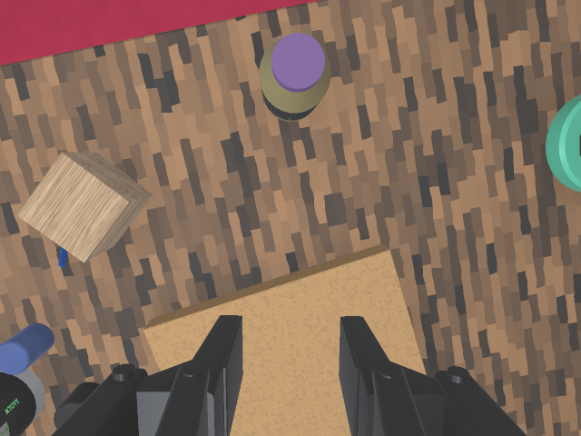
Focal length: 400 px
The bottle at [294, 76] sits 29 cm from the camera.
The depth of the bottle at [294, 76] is 29 cm.
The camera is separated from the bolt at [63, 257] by 44.7 cm.
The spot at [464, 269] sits 47.5 cm from the camera.
